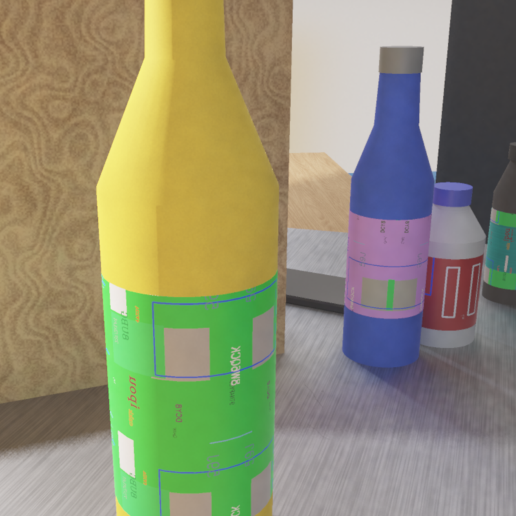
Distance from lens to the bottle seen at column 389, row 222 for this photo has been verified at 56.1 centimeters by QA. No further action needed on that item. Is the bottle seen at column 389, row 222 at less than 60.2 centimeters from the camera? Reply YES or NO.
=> YES
